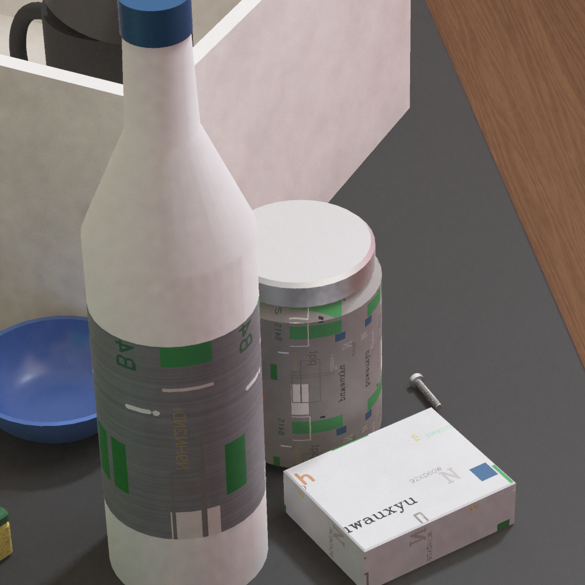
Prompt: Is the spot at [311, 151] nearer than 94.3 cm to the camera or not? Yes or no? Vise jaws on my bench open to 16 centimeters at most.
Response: no

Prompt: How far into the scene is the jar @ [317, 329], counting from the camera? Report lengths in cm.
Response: 112.9 cm

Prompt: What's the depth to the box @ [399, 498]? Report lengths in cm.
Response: 112.7 cm

